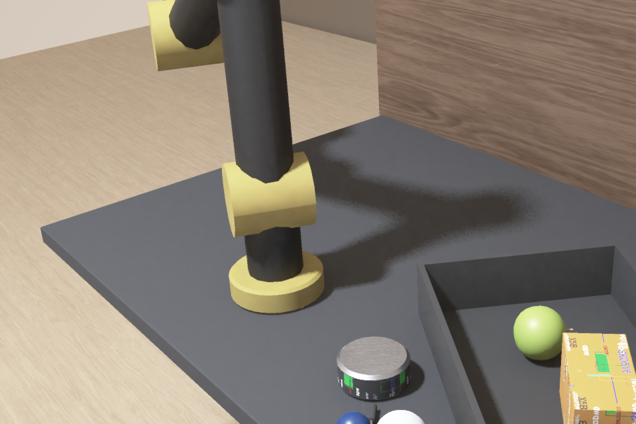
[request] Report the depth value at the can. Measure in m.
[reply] about 1.052 m
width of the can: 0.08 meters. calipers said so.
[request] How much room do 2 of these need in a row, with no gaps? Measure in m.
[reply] 0.16 m
